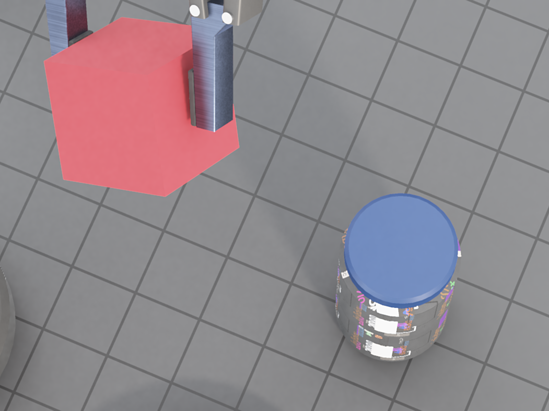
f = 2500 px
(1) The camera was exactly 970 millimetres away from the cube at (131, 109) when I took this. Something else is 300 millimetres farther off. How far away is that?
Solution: 1270 millimetres
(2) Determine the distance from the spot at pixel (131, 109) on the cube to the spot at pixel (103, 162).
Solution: 31 millimetres
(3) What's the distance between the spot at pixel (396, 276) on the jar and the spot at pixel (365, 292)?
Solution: 17 millimetres
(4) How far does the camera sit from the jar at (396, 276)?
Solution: 1201 millimetres
